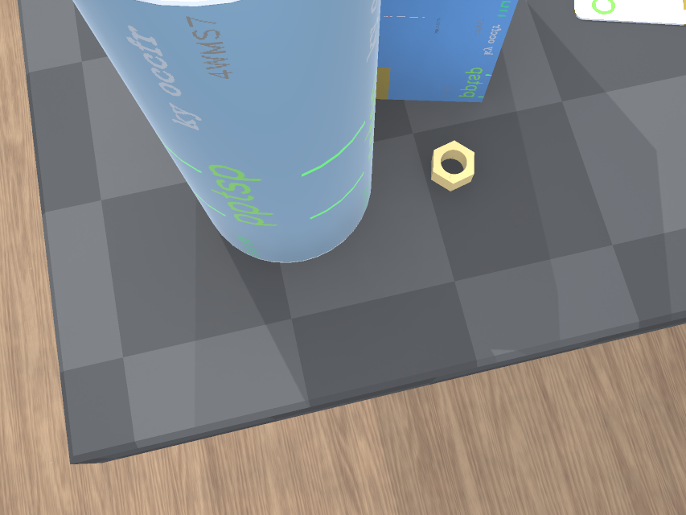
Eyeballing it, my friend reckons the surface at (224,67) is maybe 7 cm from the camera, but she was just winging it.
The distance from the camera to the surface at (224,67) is 10 cm.
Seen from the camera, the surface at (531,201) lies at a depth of 22 cm.
